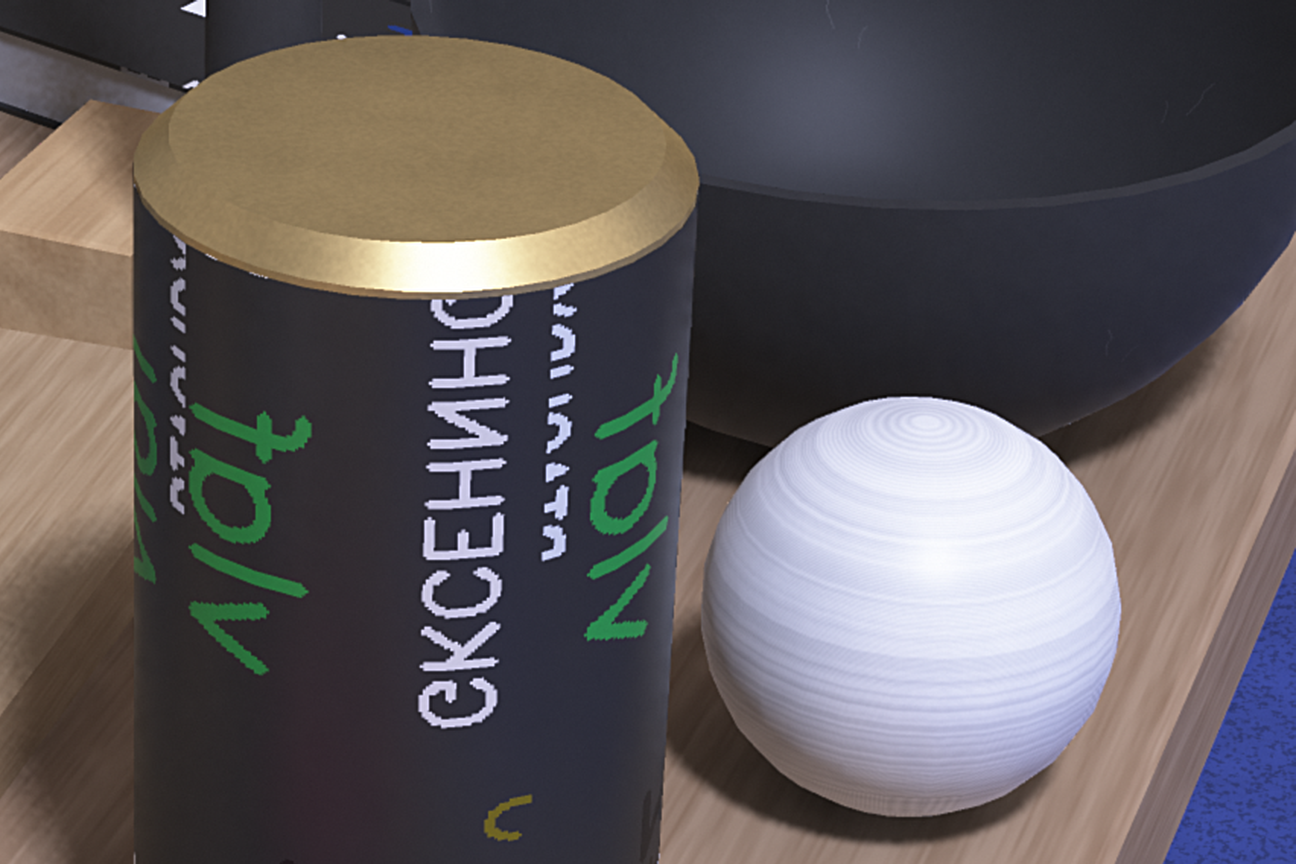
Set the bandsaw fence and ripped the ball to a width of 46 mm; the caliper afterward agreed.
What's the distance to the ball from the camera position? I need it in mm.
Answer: The camera depth at the ball is 539 mm.
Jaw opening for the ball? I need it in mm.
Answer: The ball measures 46 mm across.
